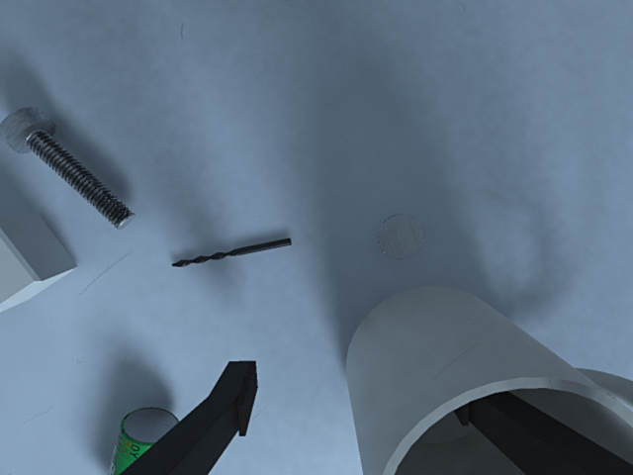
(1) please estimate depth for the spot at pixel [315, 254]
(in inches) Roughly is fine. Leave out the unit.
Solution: 7
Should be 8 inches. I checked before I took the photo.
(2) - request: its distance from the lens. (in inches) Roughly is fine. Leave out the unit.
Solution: 8
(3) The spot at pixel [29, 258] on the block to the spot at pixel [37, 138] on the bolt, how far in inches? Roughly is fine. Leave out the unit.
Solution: 2
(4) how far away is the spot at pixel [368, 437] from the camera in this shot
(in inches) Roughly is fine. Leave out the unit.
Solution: 5
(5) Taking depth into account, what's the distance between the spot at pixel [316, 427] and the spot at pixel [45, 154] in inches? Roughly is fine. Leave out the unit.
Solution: 8
